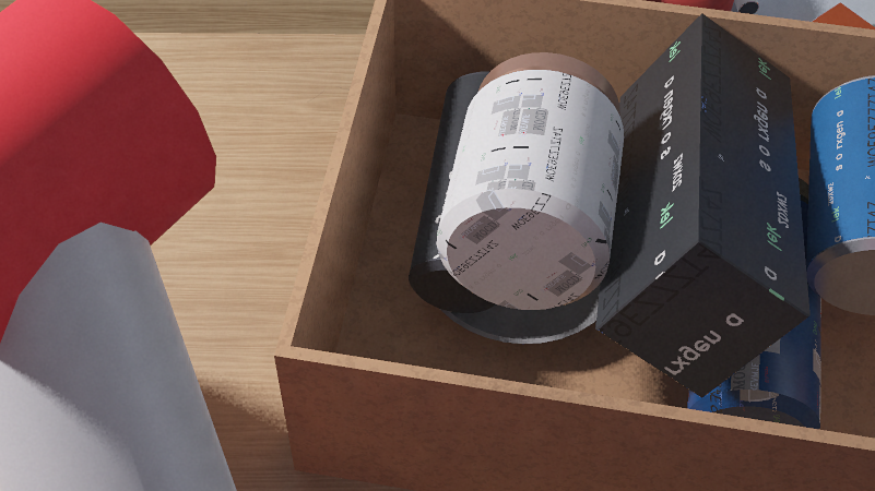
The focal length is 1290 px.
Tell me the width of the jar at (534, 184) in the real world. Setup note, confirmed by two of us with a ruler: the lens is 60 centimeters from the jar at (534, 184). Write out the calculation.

Distance from the camera = 60.0 cm (from the question)
Opposite edges: (452, 171), (617, 190)
Size in the image = √((617 - 452)² + (190 - 171)²) = 166 px
True size = distance from the camera · size in the image / focal length = 60.0 · 166 / 1290 = 7.7 cm
